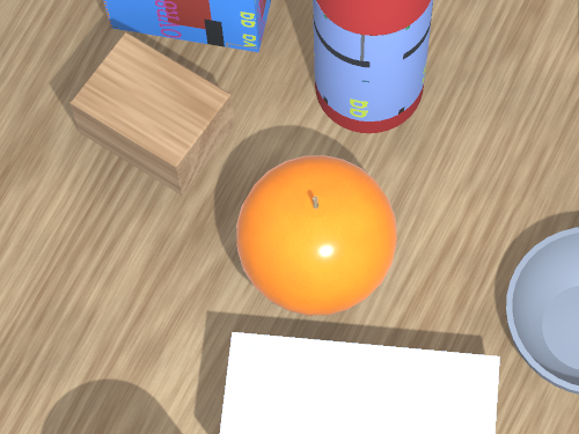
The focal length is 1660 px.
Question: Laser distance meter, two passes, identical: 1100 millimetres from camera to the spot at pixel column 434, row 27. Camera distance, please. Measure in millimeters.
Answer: 1100 millimetres

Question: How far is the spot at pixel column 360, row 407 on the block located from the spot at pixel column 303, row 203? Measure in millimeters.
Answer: 122 millimetres

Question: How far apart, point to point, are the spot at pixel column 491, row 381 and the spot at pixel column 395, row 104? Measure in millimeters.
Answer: 195 millimetres

